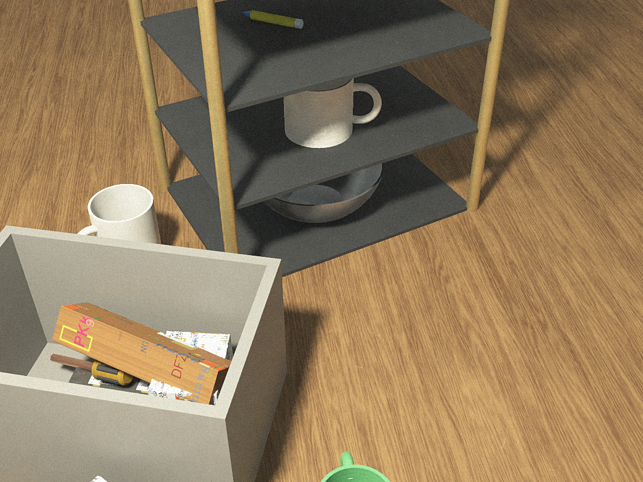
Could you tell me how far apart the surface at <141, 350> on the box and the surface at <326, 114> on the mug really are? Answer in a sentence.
It comes to 37.8cm.
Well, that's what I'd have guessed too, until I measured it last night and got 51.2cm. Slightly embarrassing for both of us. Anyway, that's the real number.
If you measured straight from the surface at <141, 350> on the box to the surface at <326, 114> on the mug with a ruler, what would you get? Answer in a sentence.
I get 51.2cm.
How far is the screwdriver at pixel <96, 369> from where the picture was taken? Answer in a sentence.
It's 110.2cm away.
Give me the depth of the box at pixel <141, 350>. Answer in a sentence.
It's 104.6cm away.
